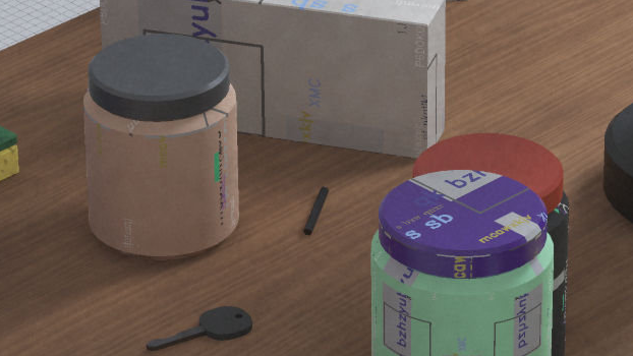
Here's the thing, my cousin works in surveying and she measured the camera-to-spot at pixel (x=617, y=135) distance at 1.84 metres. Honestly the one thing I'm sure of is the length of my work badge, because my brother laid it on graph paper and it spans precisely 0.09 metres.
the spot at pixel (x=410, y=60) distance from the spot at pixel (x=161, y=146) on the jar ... 0.17 metres
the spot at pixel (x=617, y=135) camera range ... 1.84 metres
